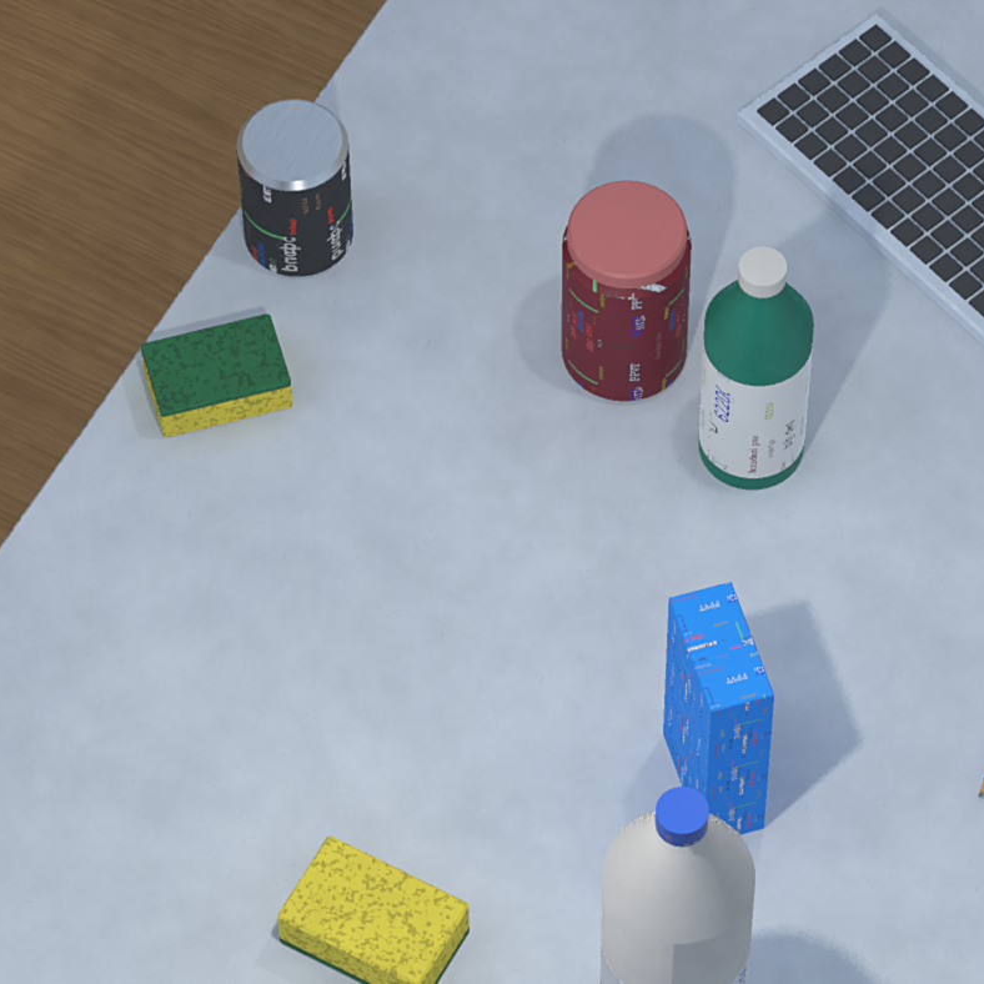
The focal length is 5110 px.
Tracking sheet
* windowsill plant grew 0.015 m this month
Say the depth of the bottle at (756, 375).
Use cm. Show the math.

Real span: about 6.8 cm
Edges: (703, 364), (810, 372)
Apparent span = sqrt((810 - 703)^2 + (372 - 364)^2) = 107 px
Depth = focal length * real span / apparent span = 5110 * 6.8 / 107 = 324.7 cm
